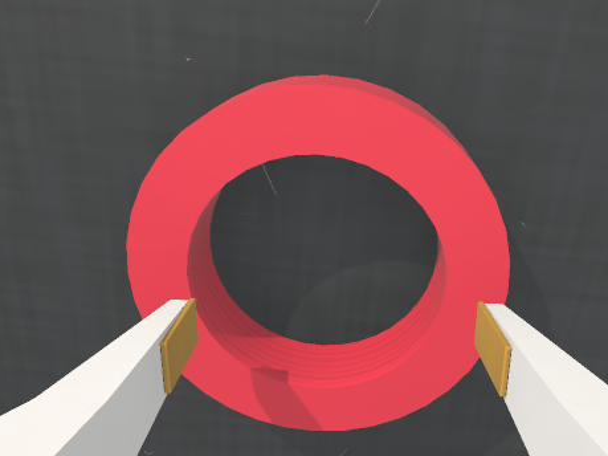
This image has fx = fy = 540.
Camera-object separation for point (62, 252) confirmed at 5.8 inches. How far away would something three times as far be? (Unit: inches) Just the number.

17.4

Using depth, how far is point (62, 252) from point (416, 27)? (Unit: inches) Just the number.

4.2

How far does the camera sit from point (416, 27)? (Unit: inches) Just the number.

4.6

